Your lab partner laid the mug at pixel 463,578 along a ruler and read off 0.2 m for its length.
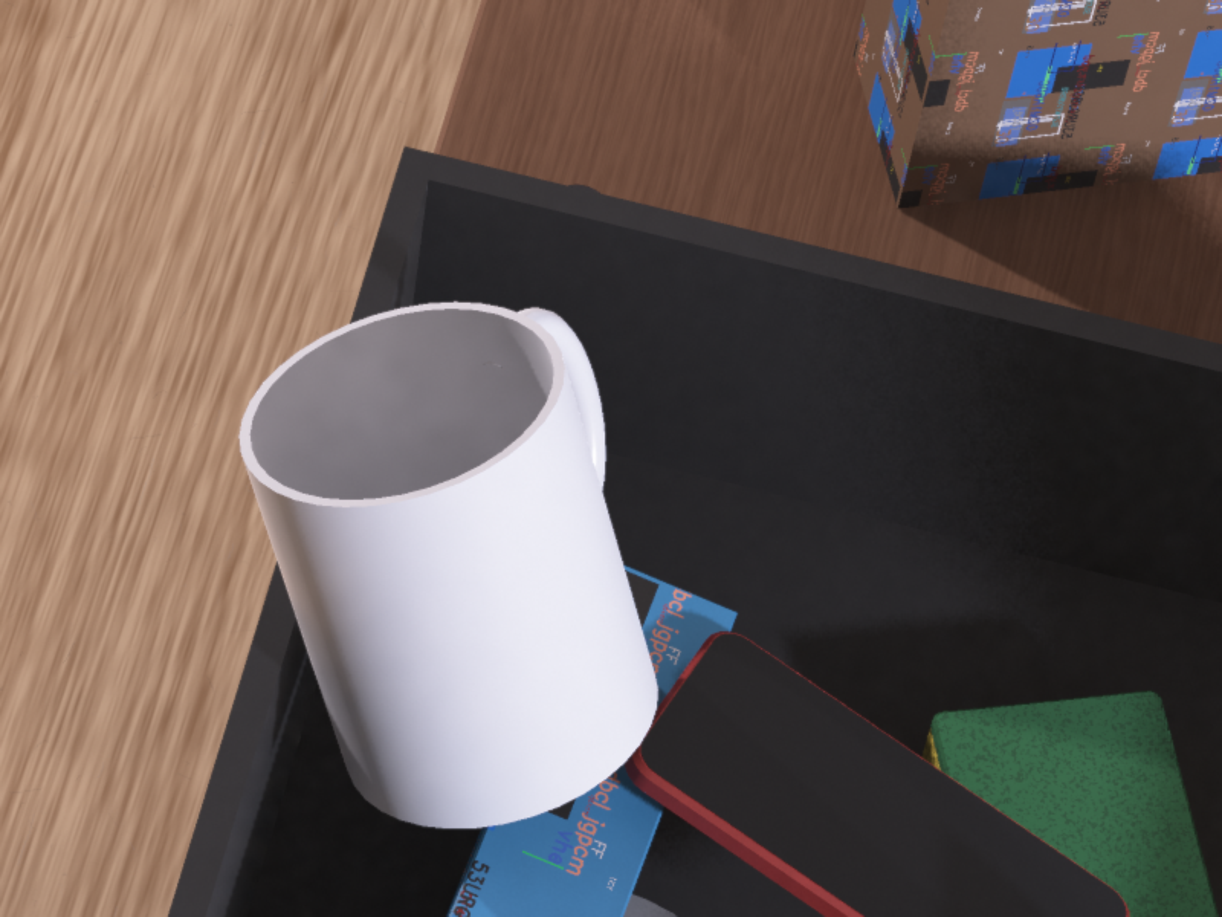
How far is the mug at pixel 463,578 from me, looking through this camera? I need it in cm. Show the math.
Physical span ~ 20.0 cm (given)
Endpoints: (384, 313), (549, 809)
Span in the image = sqrt((549 - 384)**2 + (809 - 313)**2) = 523 px
Focal length ~ 5520 px
Depth = focal length * physical span / span in the image = 5520 * 20.0 / 523 = 211.1 cm
